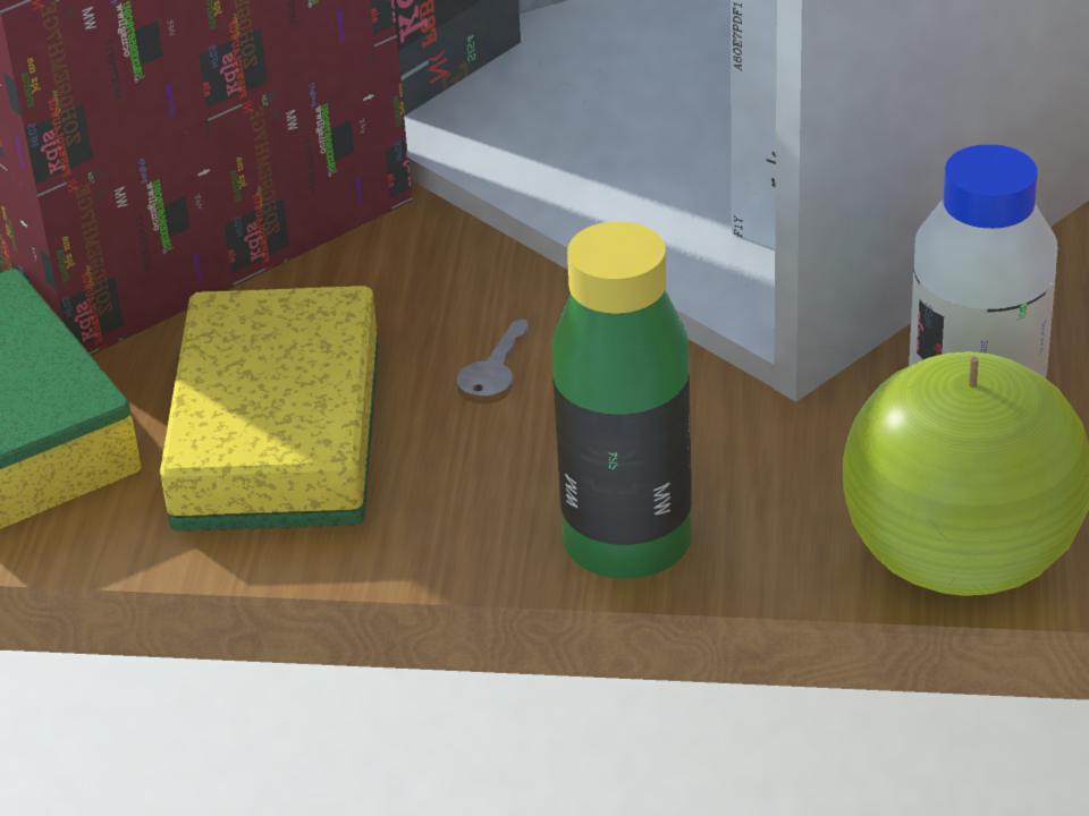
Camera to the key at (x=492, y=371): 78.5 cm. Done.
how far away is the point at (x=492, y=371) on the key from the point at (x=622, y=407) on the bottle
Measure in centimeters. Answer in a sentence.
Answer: Going straight from the point at (x=622, y=407) on the bottle to the point at (x=492, y=371) on the key covers 11 cm.
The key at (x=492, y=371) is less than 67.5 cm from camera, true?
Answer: No
